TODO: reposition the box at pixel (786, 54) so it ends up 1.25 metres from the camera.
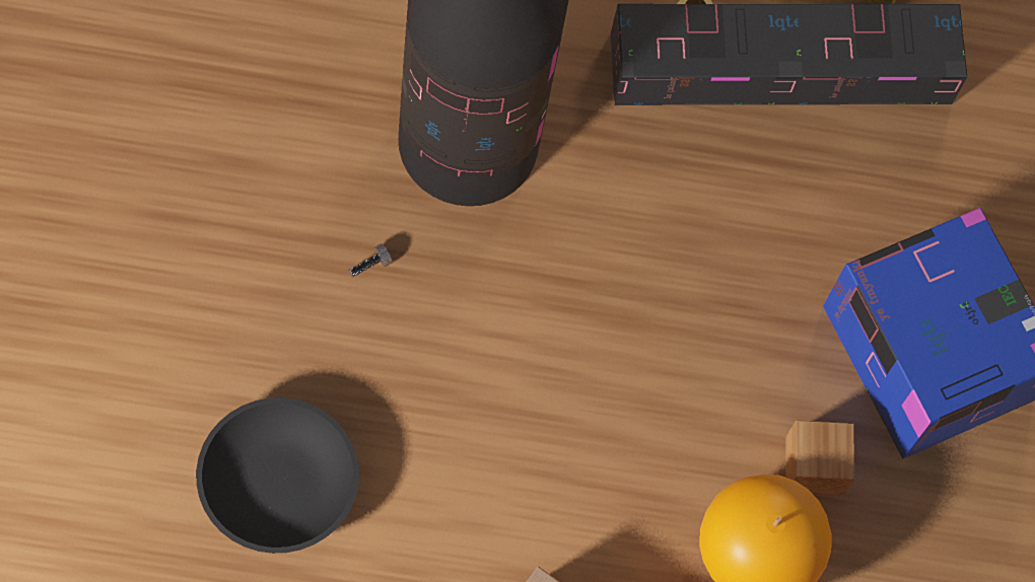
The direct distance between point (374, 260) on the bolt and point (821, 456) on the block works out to 0.26 metres.
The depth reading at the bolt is 1.36 metres.
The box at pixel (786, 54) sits 1.38 metres from the camera.
